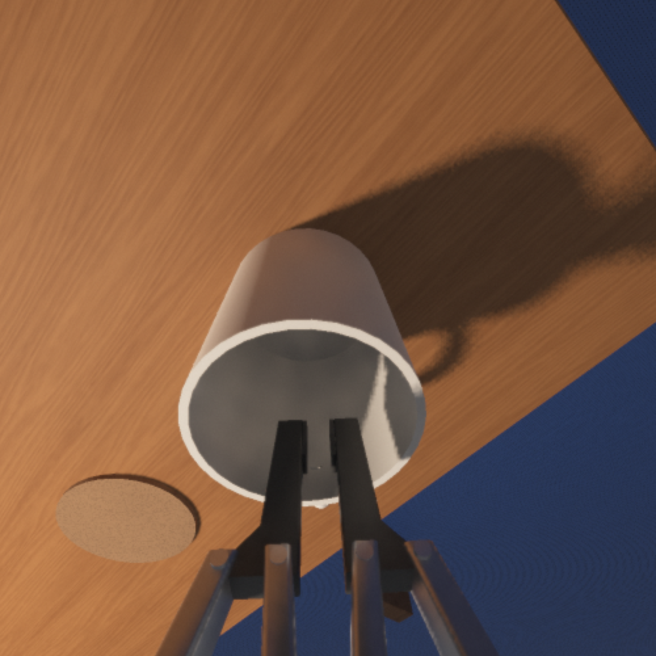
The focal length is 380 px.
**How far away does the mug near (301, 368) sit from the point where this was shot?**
220 millimeters

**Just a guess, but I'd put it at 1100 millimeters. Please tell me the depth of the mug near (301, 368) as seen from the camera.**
220 millimeters

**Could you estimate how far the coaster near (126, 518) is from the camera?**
291 millimeters

